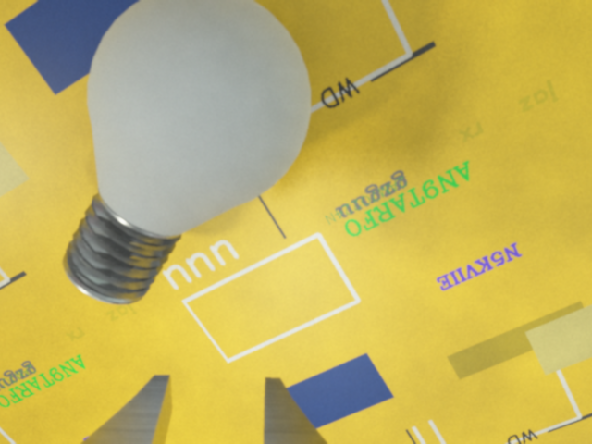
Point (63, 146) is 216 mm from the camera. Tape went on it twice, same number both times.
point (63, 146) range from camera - 216 mm.
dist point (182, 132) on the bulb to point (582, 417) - 239 mm.
